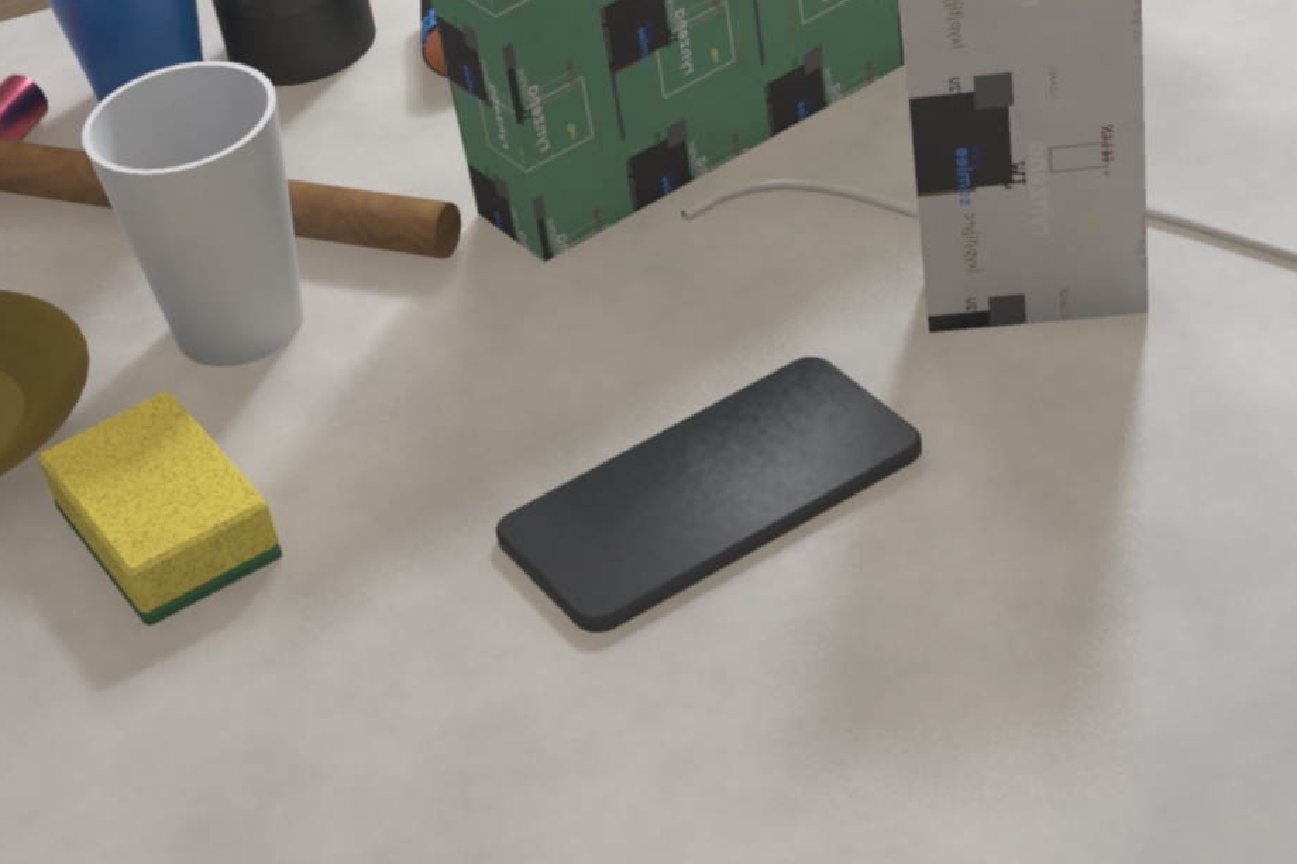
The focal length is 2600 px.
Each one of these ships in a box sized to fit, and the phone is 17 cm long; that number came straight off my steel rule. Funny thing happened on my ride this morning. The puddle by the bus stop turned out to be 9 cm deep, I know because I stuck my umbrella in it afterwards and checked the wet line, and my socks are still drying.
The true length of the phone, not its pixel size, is 17 cm.
